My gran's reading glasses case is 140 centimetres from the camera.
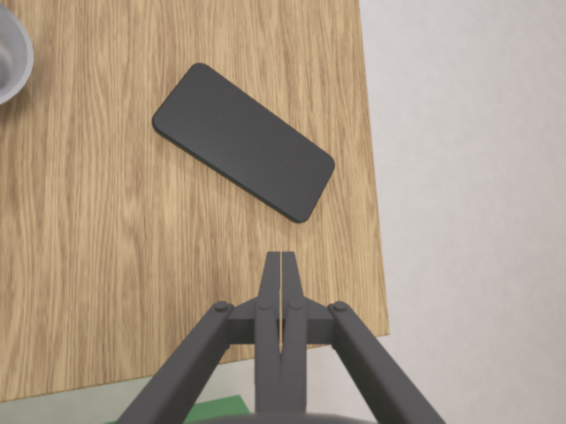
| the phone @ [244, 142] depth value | 26.2 centimetres |
